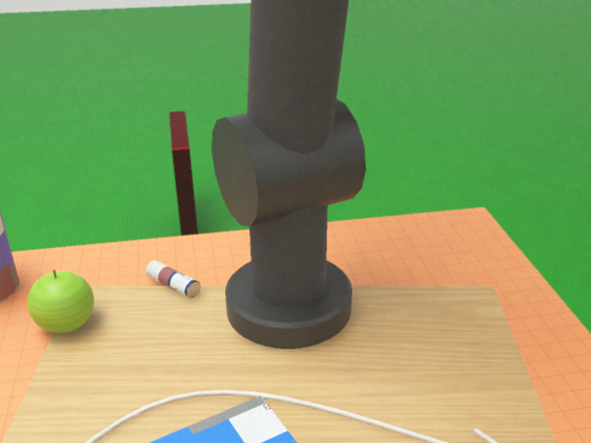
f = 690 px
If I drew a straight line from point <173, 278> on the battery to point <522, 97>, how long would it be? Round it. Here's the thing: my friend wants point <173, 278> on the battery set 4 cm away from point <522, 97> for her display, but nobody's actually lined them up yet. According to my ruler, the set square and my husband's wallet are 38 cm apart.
Looks like 286 cm.

